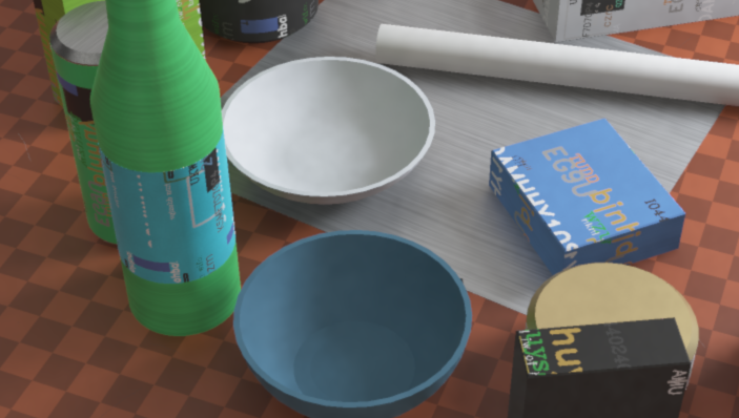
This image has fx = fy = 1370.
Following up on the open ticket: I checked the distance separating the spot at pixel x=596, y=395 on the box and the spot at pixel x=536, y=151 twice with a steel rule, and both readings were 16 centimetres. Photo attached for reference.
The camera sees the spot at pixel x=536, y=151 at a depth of 58 centimetres.
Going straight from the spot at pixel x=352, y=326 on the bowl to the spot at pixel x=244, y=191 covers 9.4 centimetres.
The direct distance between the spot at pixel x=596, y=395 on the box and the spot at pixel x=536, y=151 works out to 16 centimetres.
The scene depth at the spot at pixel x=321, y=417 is 47.7 centimetres.
